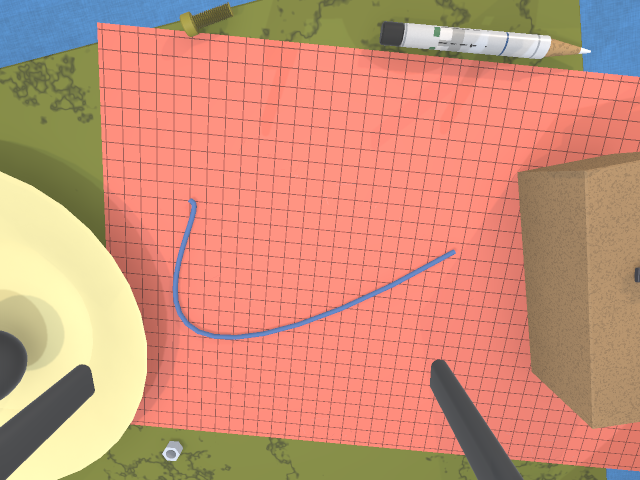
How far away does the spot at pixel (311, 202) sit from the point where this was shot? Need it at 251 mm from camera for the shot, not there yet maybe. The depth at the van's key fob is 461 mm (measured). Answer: about 225 mm
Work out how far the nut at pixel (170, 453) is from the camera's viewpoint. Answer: about 266 mm
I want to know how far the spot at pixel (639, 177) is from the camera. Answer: about 162 mm
